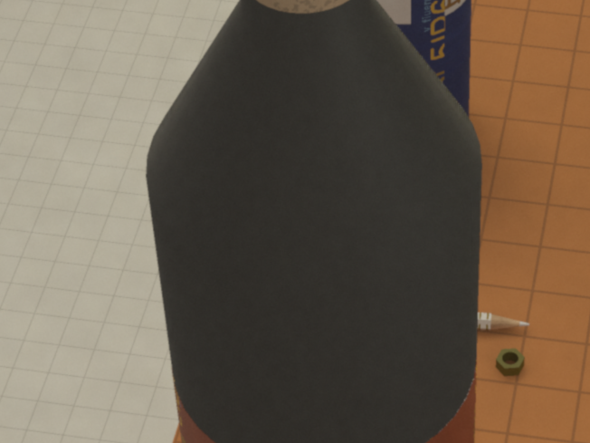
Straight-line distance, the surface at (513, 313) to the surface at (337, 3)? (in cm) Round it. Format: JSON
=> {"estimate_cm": 34}
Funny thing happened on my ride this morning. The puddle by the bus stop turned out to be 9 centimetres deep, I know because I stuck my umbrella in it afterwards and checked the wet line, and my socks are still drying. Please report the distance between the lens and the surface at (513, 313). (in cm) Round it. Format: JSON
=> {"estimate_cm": 81}
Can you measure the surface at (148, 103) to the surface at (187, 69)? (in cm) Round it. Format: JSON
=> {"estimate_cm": 6}
